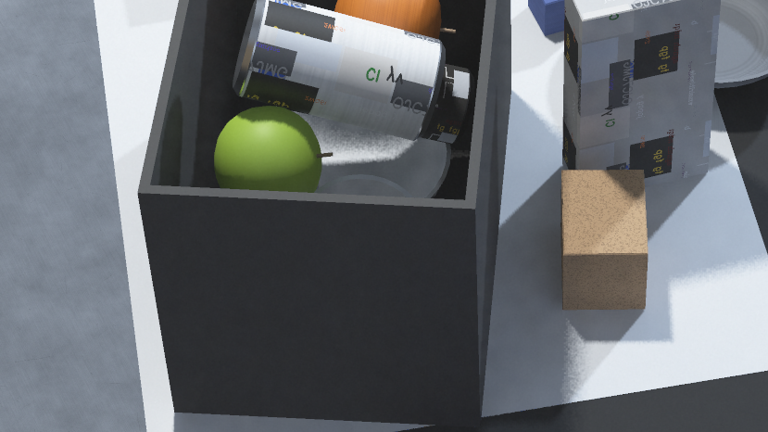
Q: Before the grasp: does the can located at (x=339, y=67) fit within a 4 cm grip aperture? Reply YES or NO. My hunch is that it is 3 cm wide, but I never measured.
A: NO.
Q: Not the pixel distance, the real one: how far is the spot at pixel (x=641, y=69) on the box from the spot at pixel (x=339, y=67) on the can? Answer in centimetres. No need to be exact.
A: It comes to 24 cm.
